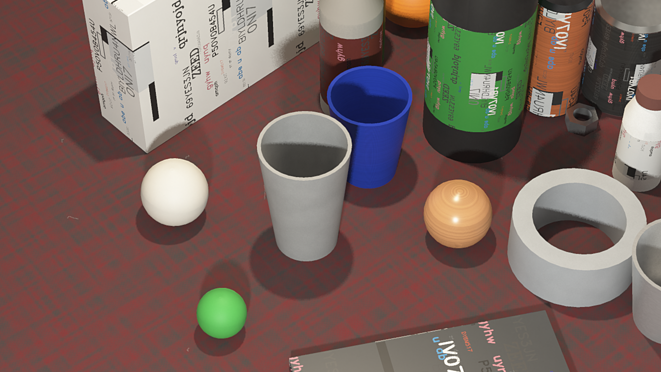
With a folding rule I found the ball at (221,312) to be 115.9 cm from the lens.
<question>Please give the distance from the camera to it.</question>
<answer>The stated value is 115.9 cm.</answer>
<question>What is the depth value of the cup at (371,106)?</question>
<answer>128.9 cm.</answer>
